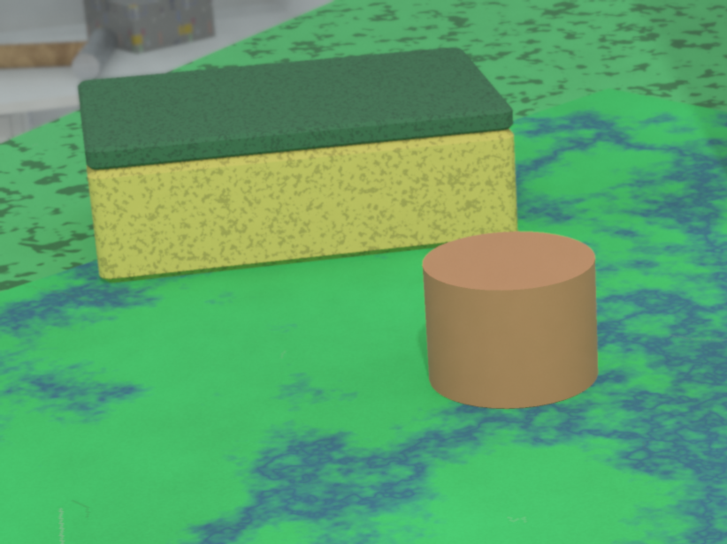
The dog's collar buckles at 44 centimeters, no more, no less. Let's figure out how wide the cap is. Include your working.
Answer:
Distance from the camera ≈ 46.3 cm
Opposite edges: (426, 323), (596, 316)
Apparent span = sqrt((596 - 426)^2 + (323 - 316)^2) = 170 px
Focal length ≈ 2100 px
Actual span = distance from the camera * apparent span / focal length = 46.3 * 170 / 2100 = 3.7 cm
